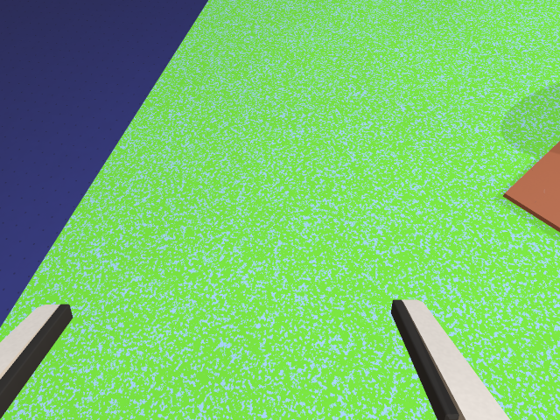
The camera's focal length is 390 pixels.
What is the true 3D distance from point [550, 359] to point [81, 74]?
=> 2.154 m.
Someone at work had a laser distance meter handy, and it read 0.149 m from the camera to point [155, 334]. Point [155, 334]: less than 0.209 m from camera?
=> Yes.
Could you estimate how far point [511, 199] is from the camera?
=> 0.169 m.
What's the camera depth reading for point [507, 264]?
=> 0.153 m.
